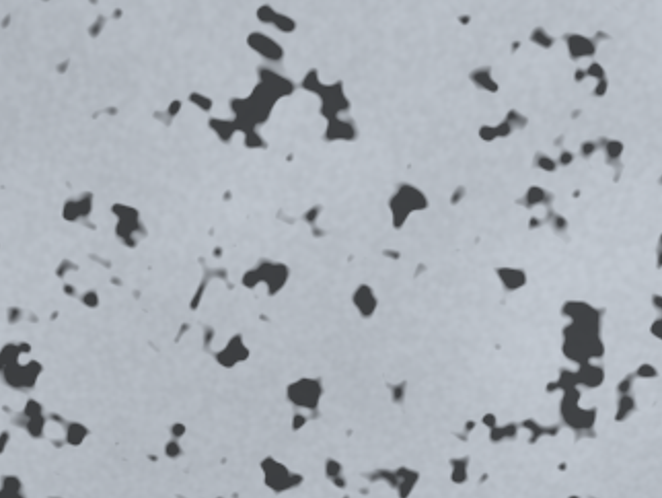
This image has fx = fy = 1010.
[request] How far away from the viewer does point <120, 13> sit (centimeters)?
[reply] 7.6
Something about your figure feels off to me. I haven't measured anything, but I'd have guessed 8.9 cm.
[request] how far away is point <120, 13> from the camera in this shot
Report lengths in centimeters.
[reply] 7.6
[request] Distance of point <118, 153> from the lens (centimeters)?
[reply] 7.8
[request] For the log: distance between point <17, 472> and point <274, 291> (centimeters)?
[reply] 2.6
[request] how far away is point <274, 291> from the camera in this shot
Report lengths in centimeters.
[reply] 8
